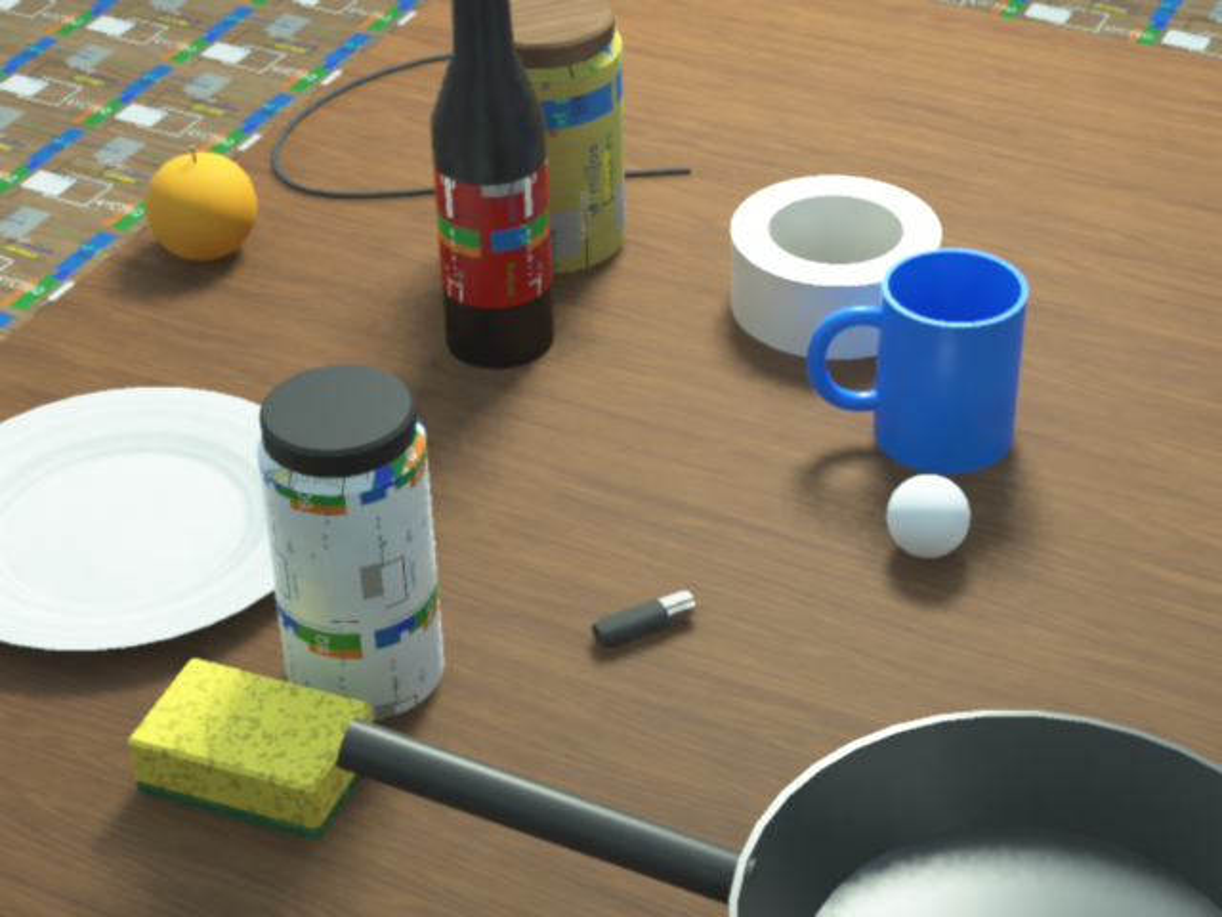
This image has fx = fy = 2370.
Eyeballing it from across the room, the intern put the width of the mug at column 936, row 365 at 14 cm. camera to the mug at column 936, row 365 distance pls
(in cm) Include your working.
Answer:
True size ≈ 10.6 cm
Opposite edges: (807, 346), (1018, 367)
Size in the image = √((1018 − 807)² + (367 − 346)²) = 212 px
Distance from the camera = focal length × true size ÷ size in the image = 2370 × 10.6 ÷ 212 = 118.5 cm
